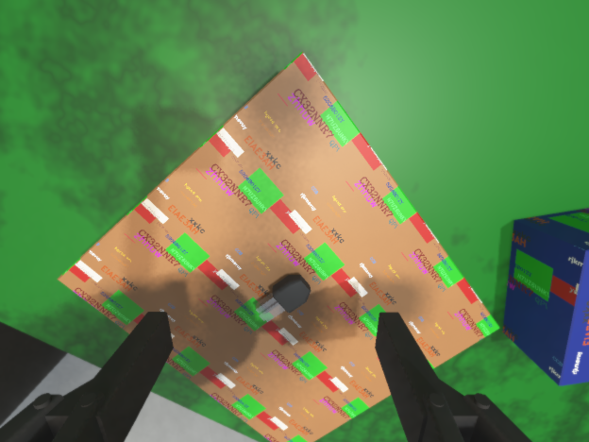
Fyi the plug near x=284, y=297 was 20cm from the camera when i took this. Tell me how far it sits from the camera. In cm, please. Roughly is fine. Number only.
20
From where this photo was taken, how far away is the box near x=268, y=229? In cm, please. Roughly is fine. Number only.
20
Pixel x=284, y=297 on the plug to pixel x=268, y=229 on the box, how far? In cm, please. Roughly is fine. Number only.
5
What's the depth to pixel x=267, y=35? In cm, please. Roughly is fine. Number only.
21
